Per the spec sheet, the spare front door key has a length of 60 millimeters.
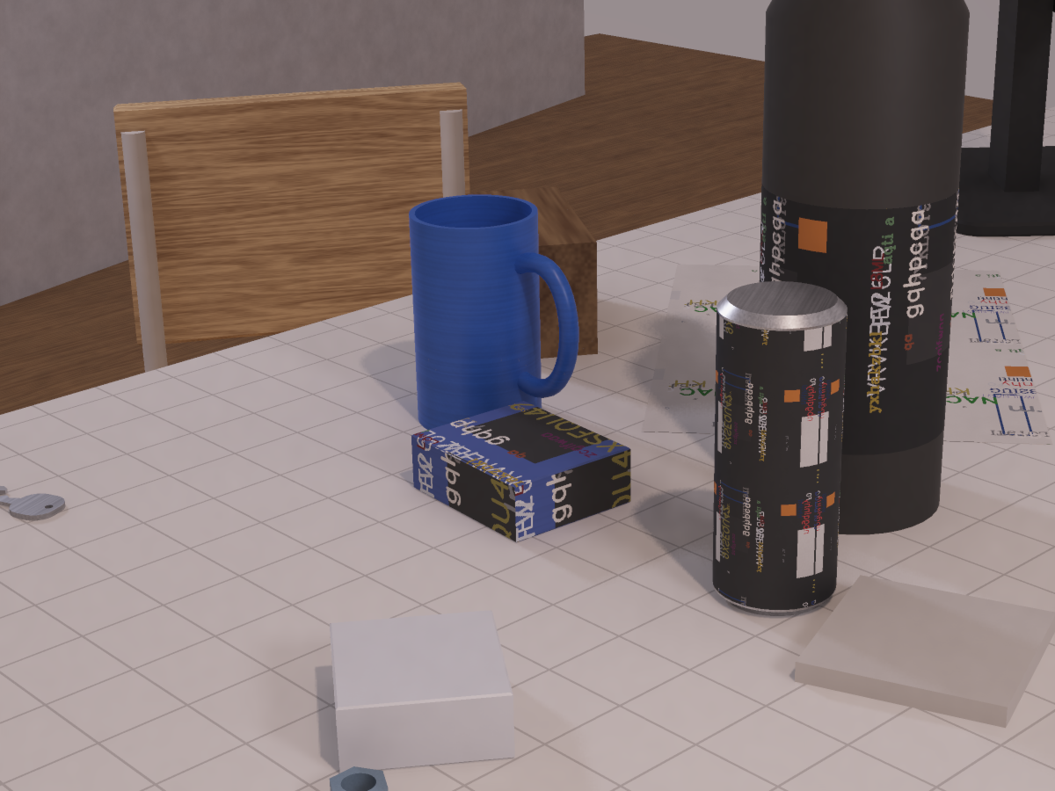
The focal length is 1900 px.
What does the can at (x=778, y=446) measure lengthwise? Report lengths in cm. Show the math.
Distance ~ 79.2 cm
Edges: (774, 615), (782, 281)
Apparent size = sqrt((782 - 774)**2 + (615 - 281)**2) = 334 px
True size = distance * apparent size / focal length = 79.2 * 334 / 1900 = 13.9 cm
